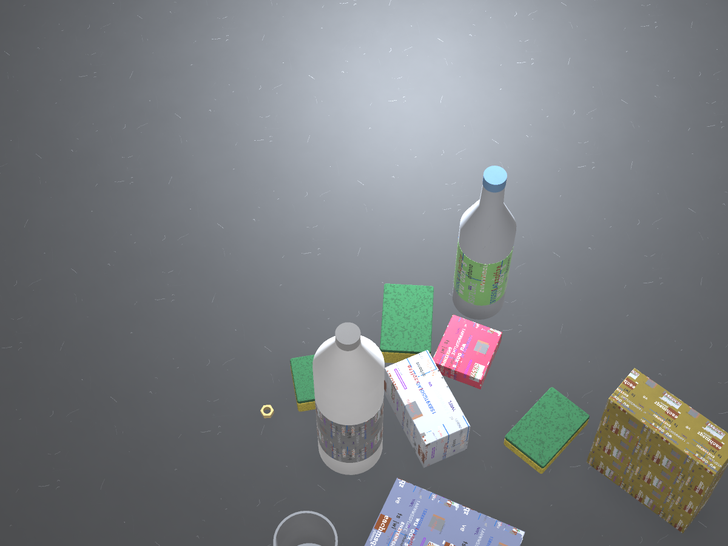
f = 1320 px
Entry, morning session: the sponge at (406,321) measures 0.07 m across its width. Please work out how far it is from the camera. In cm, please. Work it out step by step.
Actual size = 7.0 cm (from the question)
Edges: (381, 322), (431, 325)
Size in pixels = sqrt((431 - 381)^2 + (325 - 322)^2) = 50 px
Distance from the camera = focal length * actual size / size in pixels = 1320 * 7.0 / 50 = 184.8 cm
